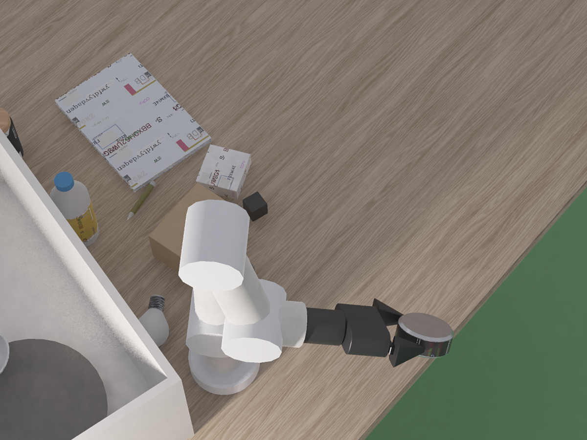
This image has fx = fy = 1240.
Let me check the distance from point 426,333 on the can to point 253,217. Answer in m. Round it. The distance is about 0.4 m.
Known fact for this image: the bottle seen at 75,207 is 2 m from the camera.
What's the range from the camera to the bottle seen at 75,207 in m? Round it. The camera is 2 m from the bottle seen at 75,207.
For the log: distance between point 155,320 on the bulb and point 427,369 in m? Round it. It comes to 1.1 m.
